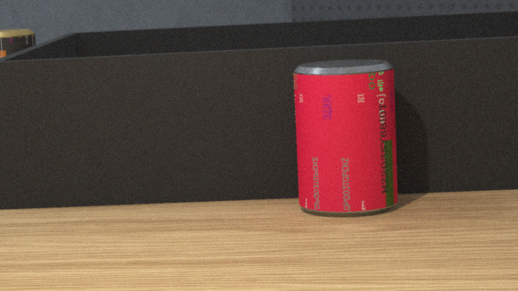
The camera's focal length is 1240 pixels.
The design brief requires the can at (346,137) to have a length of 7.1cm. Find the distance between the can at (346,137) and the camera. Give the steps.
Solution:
Actual span: about 11.5 cm
Endpoints: (343, 60), (348, 216)
Span in pixels = sqrt((348 - 343)^2 + (216 - 60)^2) = 156 px
Distance from the camera = focal length * actual span / span in pixels = 1240 * 11.5 / 156 = 91.4 cm
